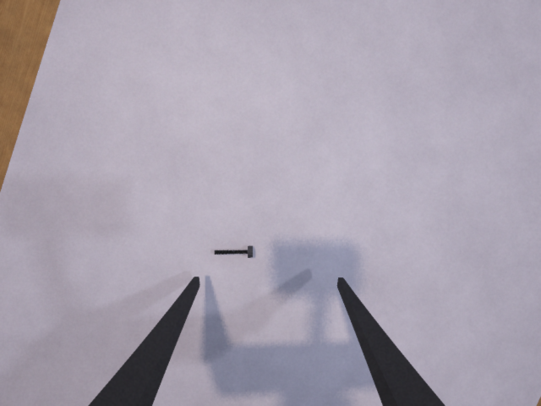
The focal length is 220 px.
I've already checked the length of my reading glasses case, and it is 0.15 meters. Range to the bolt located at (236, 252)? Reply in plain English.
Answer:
The bolt located at (236, 252) sits 0.18 meters from the camera.
